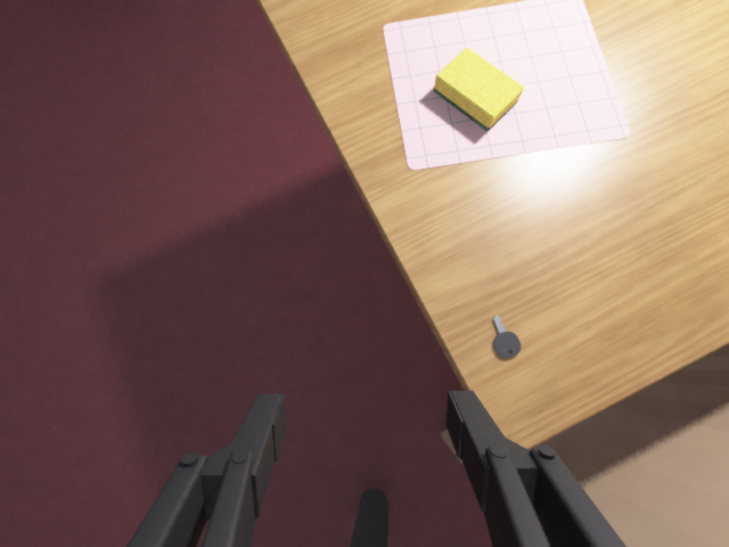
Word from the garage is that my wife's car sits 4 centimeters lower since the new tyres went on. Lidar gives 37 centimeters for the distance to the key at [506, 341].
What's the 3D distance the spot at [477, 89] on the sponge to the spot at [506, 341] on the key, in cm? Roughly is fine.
28 centimeters

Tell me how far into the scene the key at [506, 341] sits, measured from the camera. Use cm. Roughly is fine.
37 centimeters

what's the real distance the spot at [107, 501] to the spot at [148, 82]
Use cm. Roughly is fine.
152 centimeters

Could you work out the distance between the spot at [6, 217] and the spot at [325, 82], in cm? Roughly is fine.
160 centimeters

